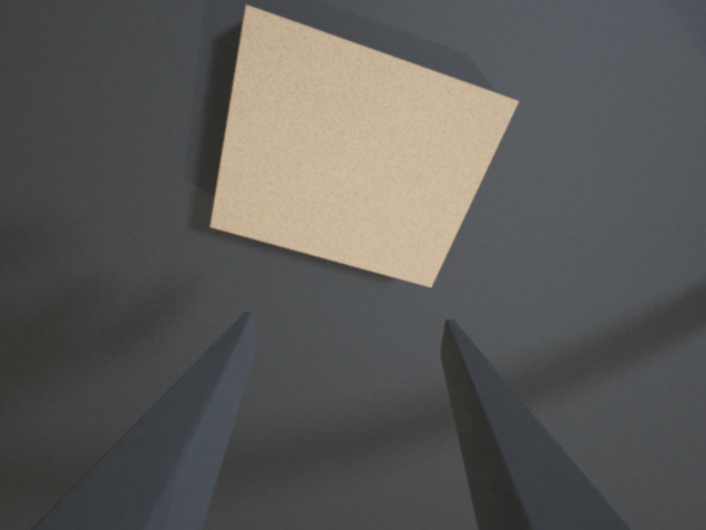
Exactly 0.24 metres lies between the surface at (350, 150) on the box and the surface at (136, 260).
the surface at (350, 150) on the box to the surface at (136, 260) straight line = 0.24 metres
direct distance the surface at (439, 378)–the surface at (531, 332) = 0.11 metres
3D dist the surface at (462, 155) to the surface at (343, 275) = 0.16 metres
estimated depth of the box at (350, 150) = 0.3 metres
